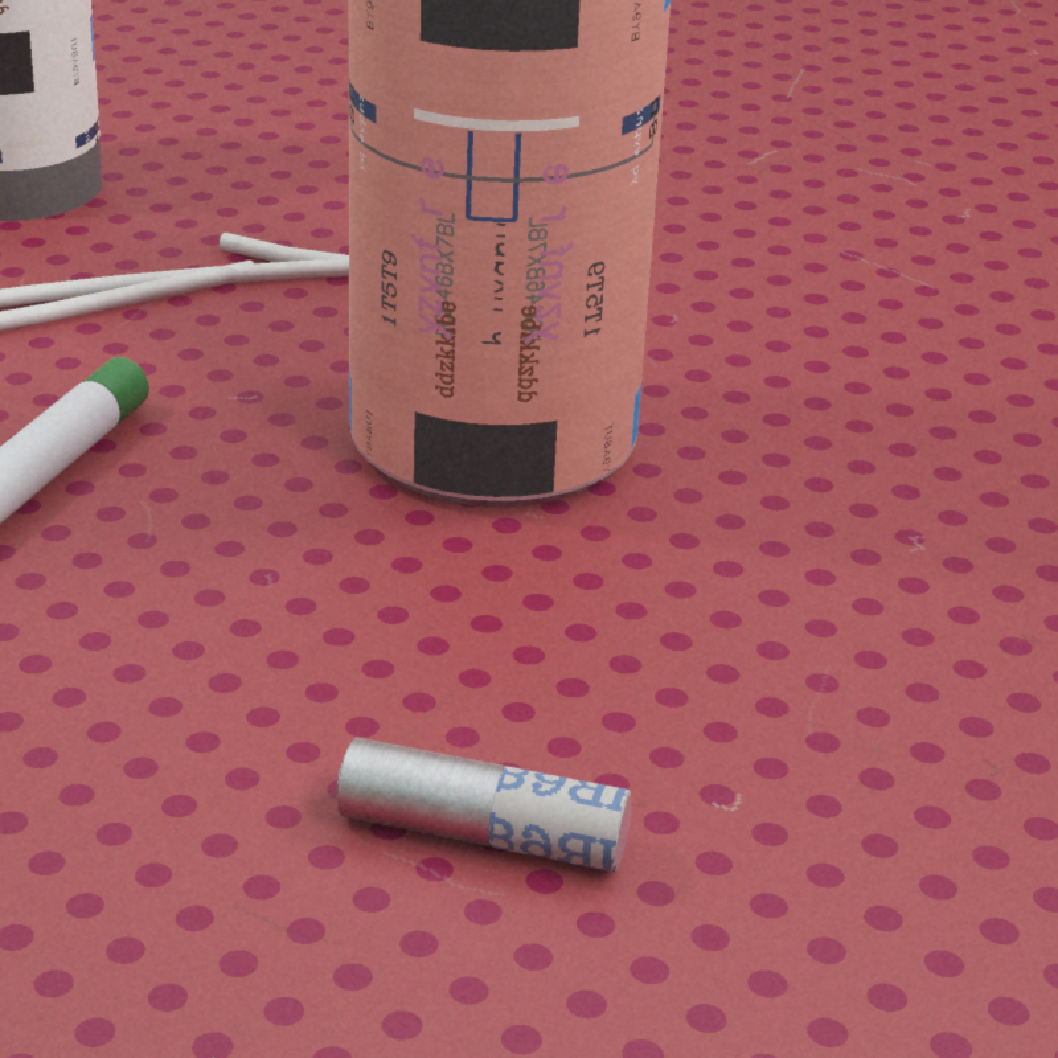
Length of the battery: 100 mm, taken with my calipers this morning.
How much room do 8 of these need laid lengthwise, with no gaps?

800 mm

